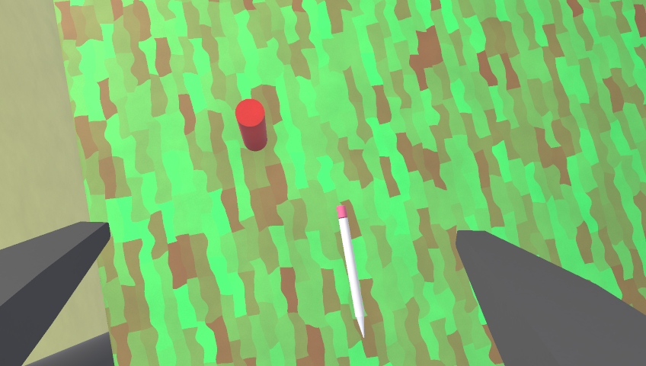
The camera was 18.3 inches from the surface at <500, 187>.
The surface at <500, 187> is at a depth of 18.3 inches.
